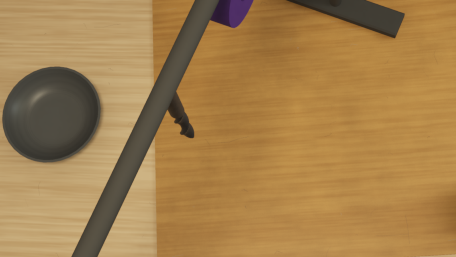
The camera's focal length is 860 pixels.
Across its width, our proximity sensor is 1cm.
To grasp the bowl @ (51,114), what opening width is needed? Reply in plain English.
I'd estimate 11.8cm.

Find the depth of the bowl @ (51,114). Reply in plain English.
Approximately 102.9cm.

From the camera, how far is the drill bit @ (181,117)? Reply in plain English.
It's about 58cm away.

